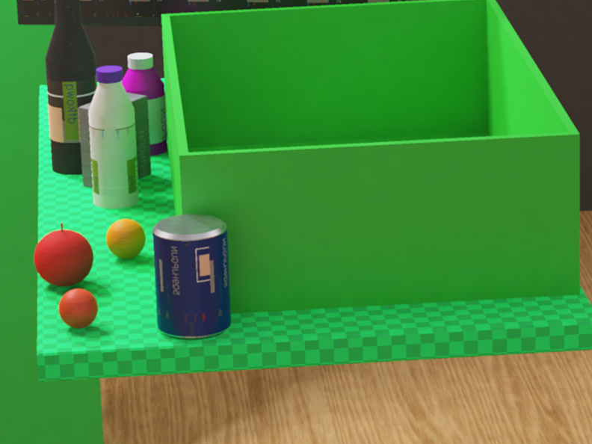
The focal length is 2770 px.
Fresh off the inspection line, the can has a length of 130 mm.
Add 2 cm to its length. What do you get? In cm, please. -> 15 cm
